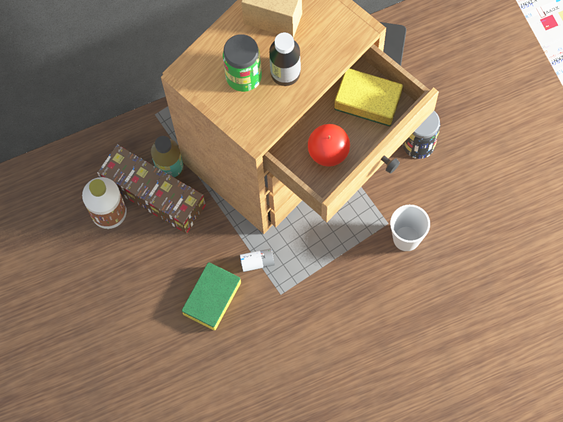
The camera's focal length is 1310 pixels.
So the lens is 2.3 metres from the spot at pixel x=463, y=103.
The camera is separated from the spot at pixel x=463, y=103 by 2.3 metres.
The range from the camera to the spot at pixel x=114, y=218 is 2.2 metres.
